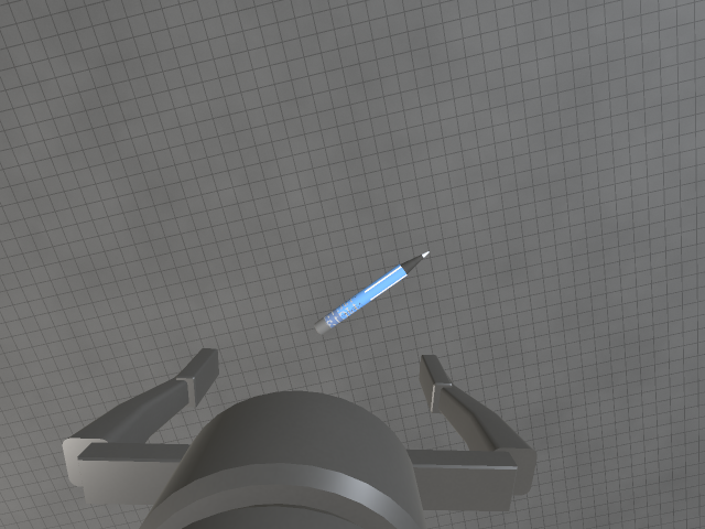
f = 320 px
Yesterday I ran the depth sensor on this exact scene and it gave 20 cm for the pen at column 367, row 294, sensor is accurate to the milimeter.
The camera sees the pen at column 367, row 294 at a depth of 20 cm.
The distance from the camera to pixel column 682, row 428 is 23.3 cm.
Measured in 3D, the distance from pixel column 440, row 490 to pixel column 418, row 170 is 16.3 cm.
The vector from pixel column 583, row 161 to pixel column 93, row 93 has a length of 28.7 cm.
